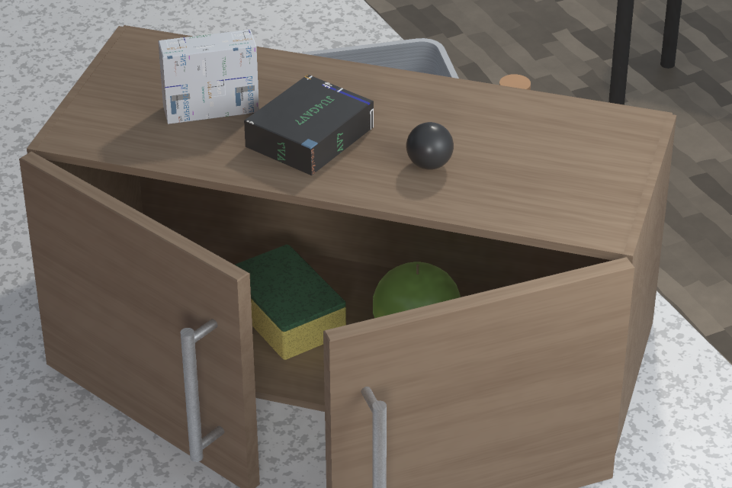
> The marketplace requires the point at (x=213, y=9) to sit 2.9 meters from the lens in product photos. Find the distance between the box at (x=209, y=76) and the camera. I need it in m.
1.7
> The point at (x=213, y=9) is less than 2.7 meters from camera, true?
Yes.
